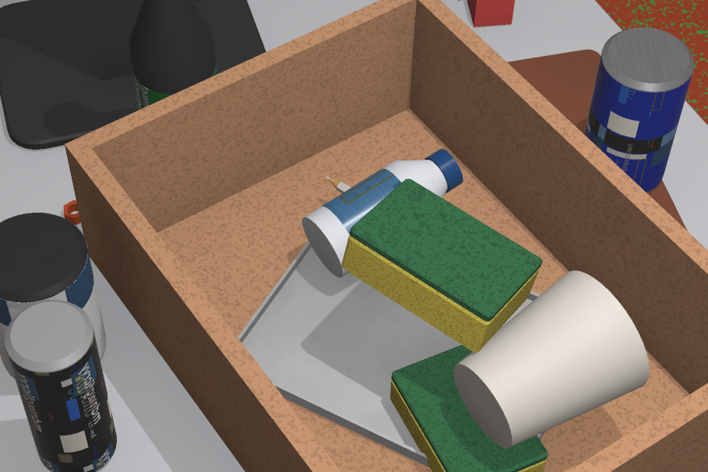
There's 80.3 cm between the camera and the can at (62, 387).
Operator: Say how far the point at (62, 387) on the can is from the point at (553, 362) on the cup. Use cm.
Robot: ~28.2 cm.
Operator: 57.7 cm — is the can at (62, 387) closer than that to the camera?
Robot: No.
